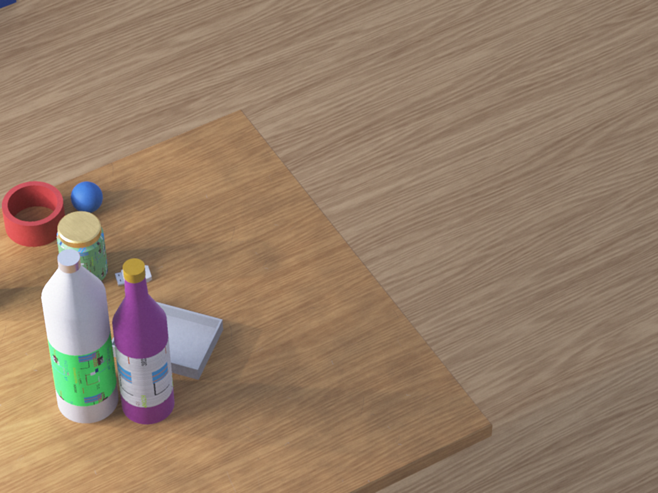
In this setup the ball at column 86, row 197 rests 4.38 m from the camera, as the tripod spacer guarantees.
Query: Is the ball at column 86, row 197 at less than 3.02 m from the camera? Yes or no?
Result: No
